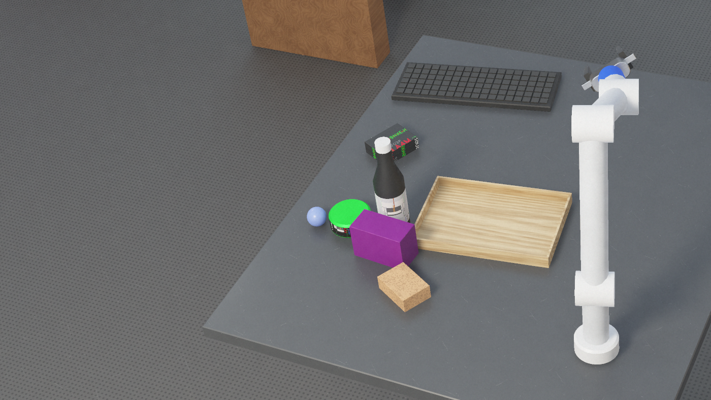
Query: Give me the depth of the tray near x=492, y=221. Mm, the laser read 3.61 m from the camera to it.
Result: From what you told me, 3.61 m.
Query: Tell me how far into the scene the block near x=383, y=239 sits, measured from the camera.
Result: It's 3.47 m away.
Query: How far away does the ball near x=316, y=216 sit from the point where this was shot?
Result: It's 3.66 m away.
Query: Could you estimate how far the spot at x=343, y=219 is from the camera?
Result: The depth is 3.63 m.
